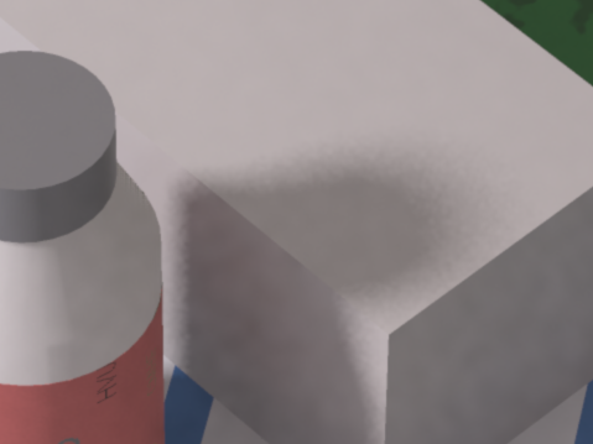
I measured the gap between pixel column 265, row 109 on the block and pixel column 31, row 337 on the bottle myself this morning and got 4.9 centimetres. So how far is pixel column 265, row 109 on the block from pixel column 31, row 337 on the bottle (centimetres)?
4.9

